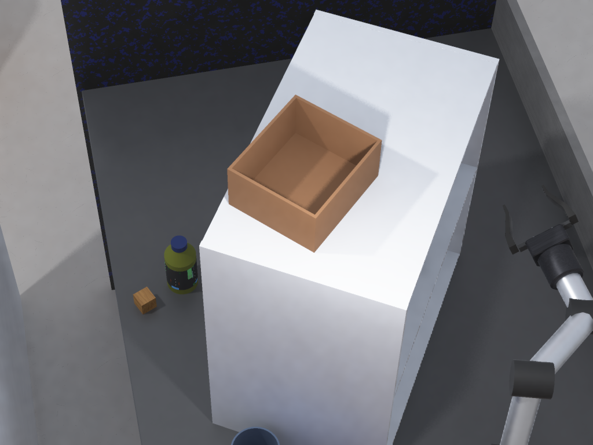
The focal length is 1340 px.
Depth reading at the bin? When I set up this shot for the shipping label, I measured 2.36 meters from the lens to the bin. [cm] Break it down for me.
Distance ~ 236.0 cm (from the question)
There's nothing to calculate: the depth is 236.0 cm.
